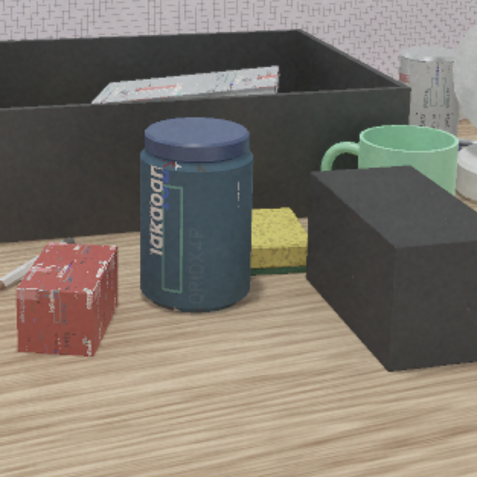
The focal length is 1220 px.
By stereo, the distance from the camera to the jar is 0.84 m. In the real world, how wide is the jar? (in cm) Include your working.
Depth = 84.0 cm (from the question)
Edges: (140, 214), (250, 214)
Span in pixels = 250 - 140 = 110 px
True span = depth * span in pixels / focal length = 84.0 * 110 / 1220 = 7.6 cm
